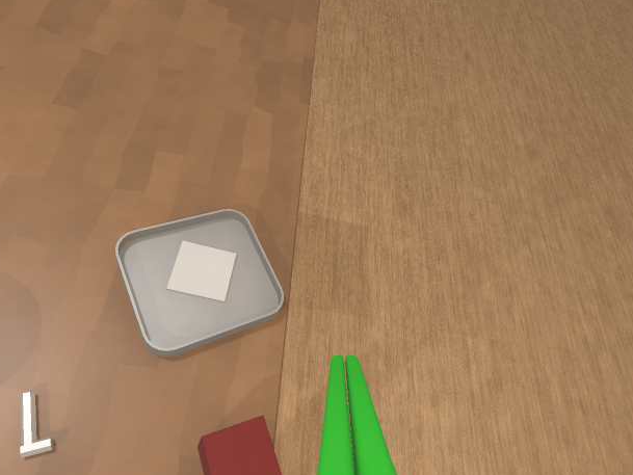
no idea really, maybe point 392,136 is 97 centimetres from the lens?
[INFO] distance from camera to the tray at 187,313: 43.1 centimetres
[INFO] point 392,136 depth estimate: 210.1 centimetres
